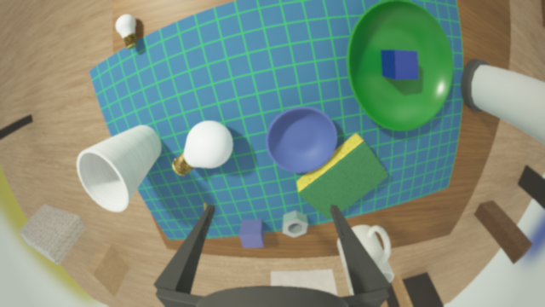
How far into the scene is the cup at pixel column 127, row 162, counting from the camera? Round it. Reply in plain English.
I'd say 7 inches.
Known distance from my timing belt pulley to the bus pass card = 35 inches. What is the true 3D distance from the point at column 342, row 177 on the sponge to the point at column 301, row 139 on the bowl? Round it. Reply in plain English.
I get 3 inches.
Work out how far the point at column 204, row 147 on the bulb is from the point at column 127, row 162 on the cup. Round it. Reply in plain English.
Approximately 4 inches.
